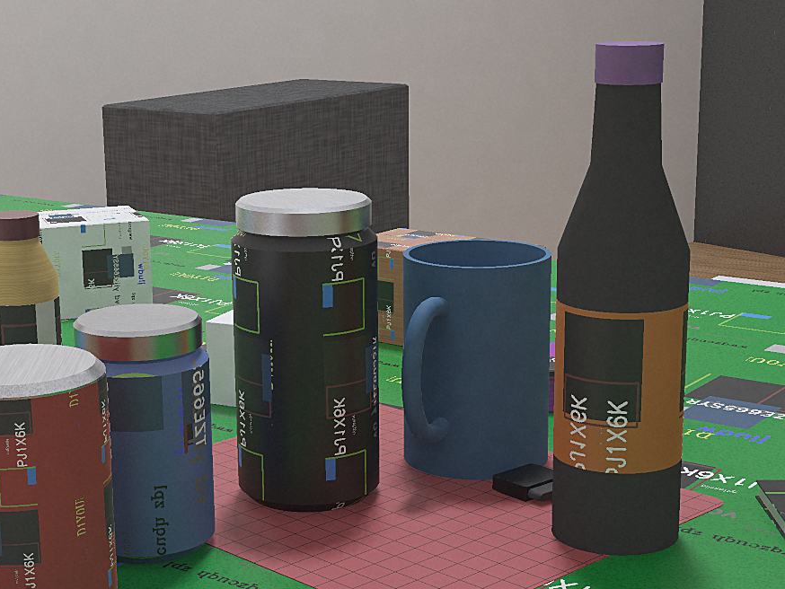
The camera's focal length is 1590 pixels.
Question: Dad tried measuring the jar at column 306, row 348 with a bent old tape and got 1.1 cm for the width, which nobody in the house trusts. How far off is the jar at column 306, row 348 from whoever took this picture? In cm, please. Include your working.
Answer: Real span ≈ 7.1 cm
Endpoints: (234, 350), (377, 349)
Span in pixels = √((377 - 234)² + (350 - 349)²) = 143 px
Depth = focal length × real span / span in pixels = 1590 × 7.1 / 143 = 78.9 cm
